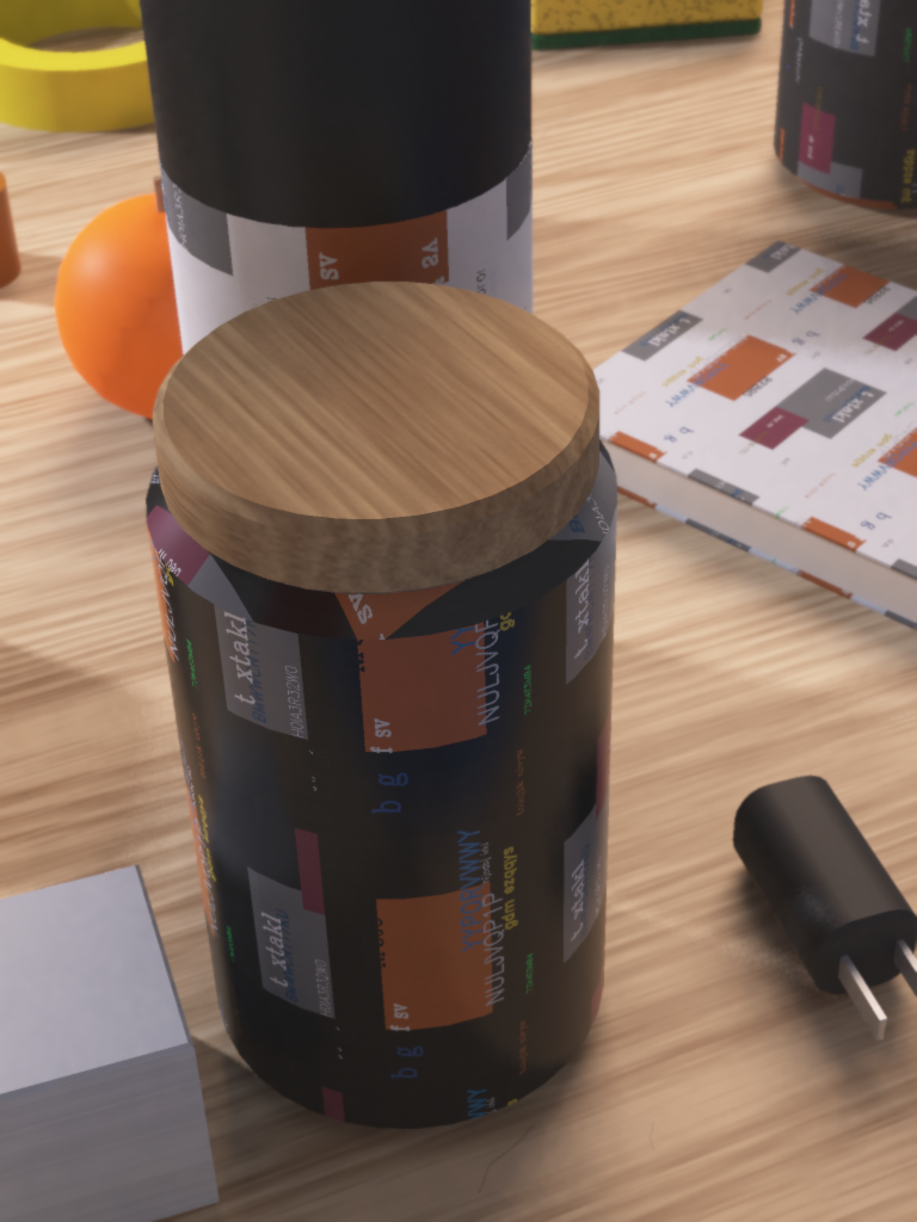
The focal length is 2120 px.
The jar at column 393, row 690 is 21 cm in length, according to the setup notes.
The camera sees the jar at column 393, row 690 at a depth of 43.9 cm.
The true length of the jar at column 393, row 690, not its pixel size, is 21 cm.
